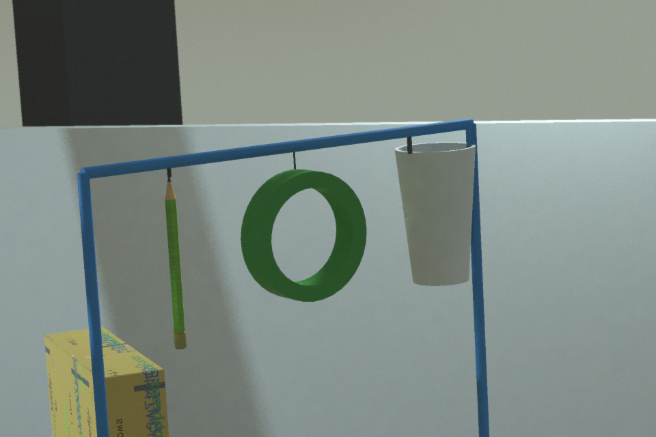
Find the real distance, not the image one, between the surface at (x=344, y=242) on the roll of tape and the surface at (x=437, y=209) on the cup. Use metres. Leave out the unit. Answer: 0.09
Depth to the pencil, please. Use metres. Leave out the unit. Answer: 1.36
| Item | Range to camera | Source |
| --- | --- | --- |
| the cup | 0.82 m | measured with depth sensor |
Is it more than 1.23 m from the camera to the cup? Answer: No.
